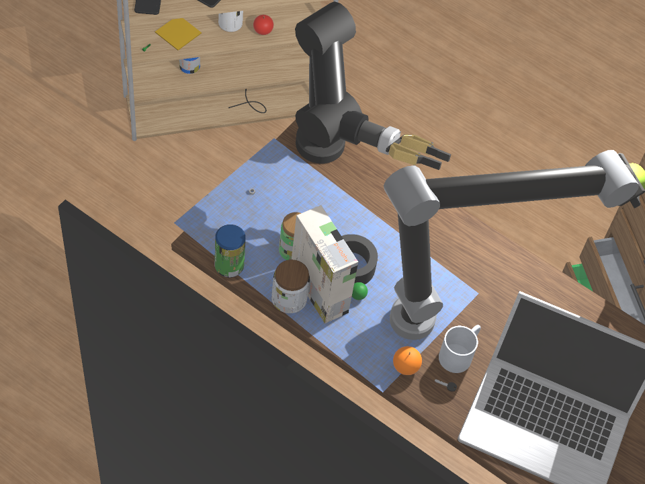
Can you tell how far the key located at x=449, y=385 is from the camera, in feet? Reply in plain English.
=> Somewhere near 9.4 ft.
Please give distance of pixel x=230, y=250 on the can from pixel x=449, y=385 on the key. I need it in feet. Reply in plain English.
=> ~1.8 ft
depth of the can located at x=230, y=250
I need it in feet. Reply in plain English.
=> 9.4 ft, roughly.
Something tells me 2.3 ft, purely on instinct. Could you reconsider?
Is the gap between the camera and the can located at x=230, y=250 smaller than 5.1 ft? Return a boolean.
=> false
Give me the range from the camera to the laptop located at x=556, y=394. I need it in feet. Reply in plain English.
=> Depth: 9.3 ft.
